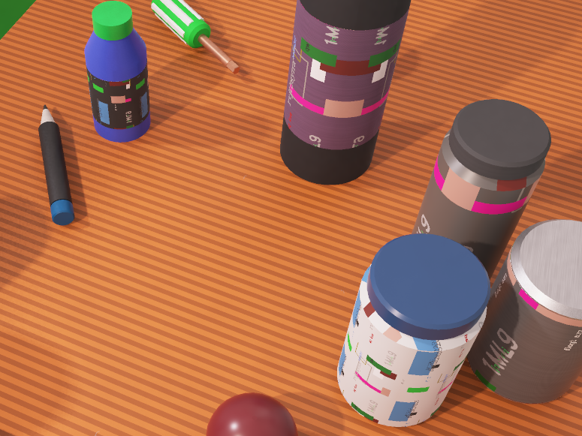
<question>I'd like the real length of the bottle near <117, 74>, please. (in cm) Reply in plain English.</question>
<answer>That's around 11.6cm.</answer>
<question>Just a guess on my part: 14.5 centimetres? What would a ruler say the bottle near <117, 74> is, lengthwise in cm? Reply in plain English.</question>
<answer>Around 11.6cm long.</answer>
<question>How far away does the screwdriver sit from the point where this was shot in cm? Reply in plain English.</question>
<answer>I'd estimate 75.5cm.</answer>
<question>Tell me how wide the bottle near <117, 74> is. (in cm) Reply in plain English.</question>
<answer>About 4.7cm.</answer>
